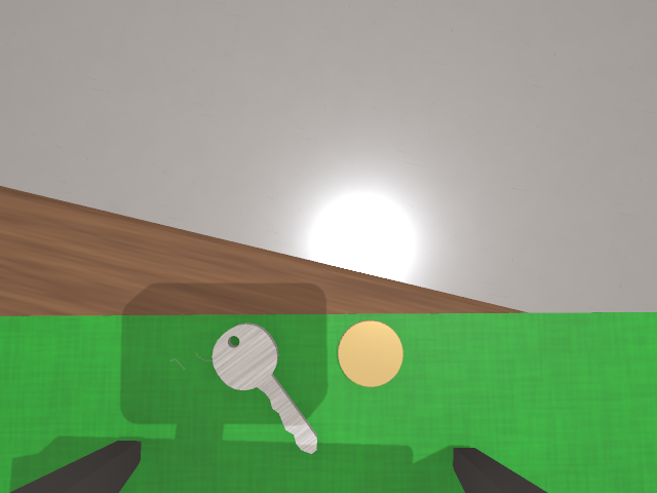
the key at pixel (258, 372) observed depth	0.127 m
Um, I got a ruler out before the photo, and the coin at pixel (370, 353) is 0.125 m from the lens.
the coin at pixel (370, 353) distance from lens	0.125 m
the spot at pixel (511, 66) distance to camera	1.011 m
